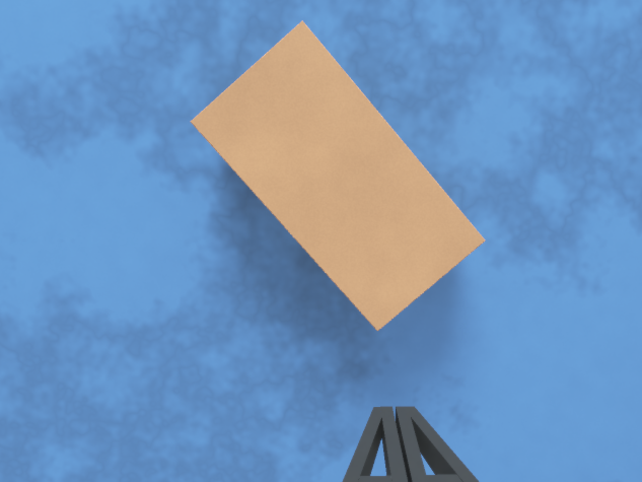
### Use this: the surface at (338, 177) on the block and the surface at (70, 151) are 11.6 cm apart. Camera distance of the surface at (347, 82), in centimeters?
approximately 18.6 cm

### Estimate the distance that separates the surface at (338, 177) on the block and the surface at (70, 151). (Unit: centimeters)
11.6 cm

